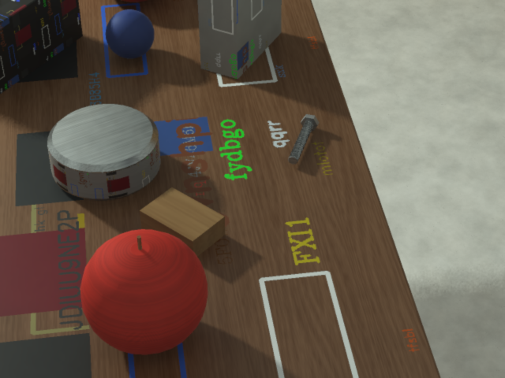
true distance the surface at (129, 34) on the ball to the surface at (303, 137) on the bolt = 189 mm.
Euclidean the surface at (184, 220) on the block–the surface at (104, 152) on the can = 86 mm.
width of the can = 82 mm.
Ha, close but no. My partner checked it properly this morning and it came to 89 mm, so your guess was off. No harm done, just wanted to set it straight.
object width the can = 89 mm.
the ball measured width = 45 mm.
